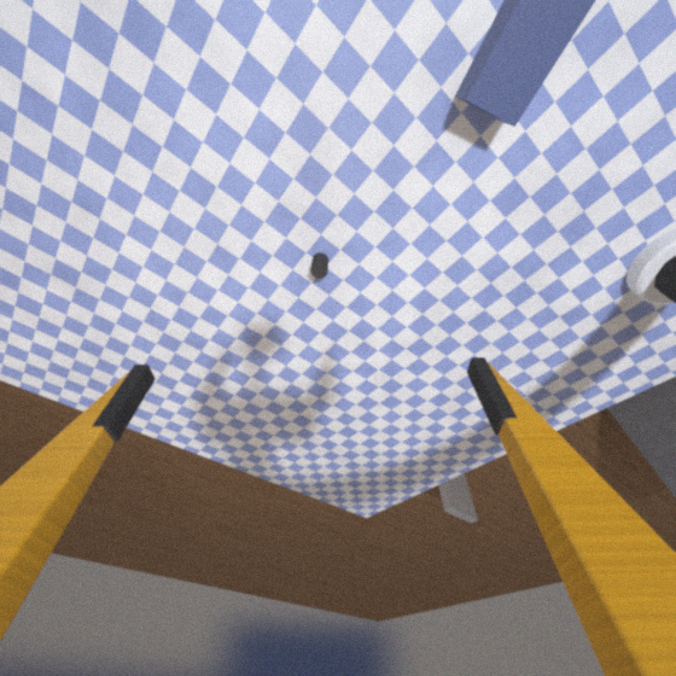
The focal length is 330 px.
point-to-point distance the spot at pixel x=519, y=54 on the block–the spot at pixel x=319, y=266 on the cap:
23 centimeters
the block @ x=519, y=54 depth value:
23 centimeters
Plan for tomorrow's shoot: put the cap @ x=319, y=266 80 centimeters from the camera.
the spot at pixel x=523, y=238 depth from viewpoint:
35 centimeters
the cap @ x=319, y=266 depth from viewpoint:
35 centimeters
